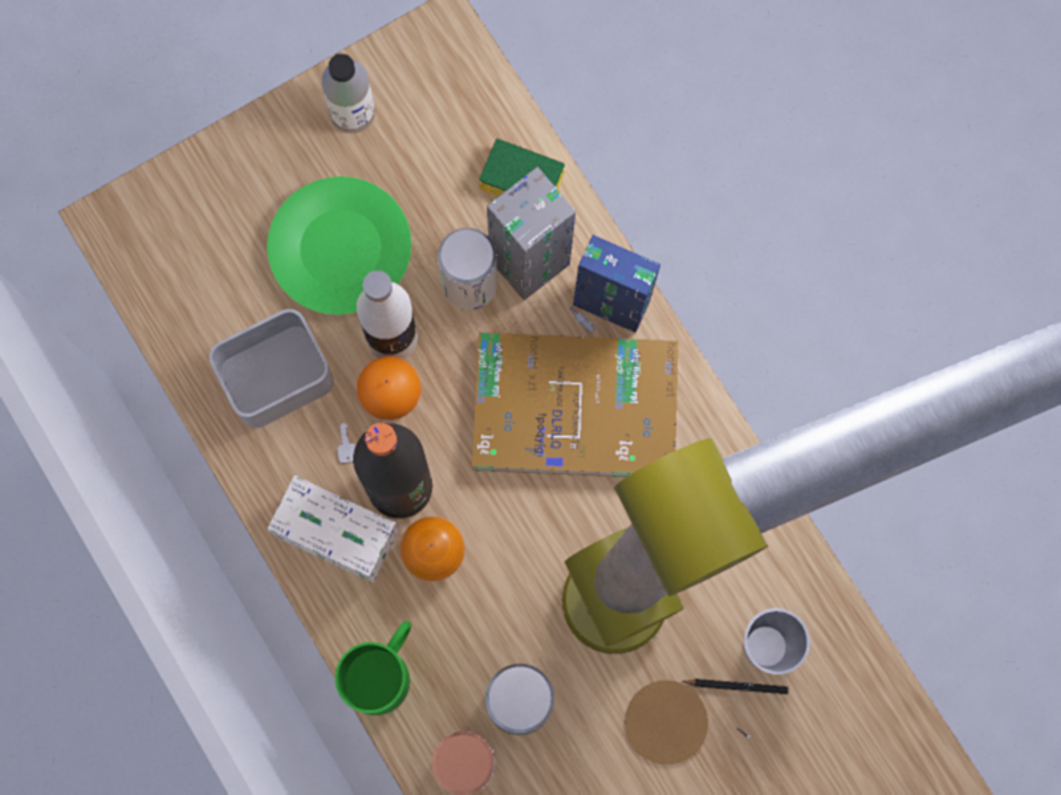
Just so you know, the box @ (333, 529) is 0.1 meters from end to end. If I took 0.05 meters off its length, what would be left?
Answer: Going by the figure you gave, it's 0.05 meters.
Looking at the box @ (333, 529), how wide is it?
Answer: 0.05 meters wide.
